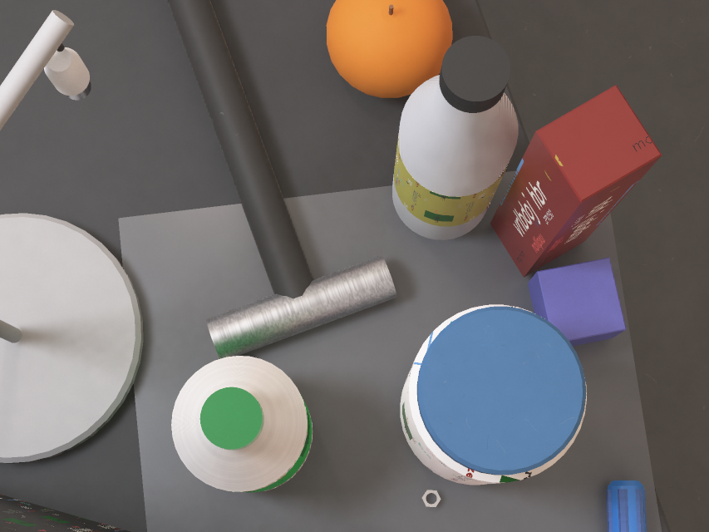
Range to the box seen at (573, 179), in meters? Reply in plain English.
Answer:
I'd estimate 0.582 meters.
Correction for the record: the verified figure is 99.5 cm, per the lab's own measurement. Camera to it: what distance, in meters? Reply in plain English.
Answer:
That's given as 0.995 meters.
